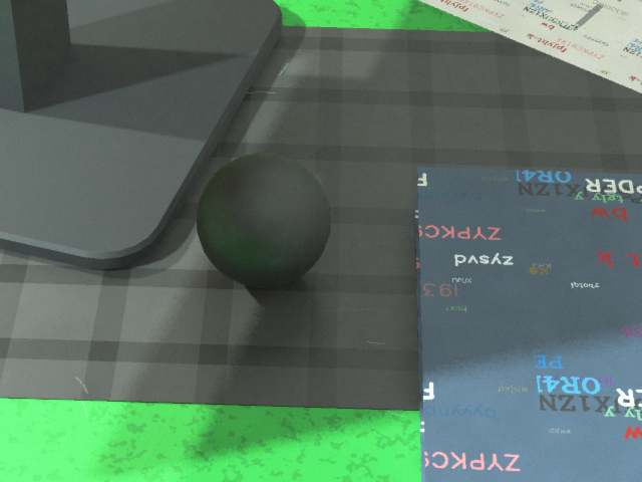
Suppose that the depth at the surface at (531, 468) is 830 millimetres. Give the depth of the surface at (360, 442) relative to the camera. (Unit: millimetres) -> 878 millimetres
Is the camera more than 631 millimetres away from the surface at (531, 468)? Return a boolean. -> true
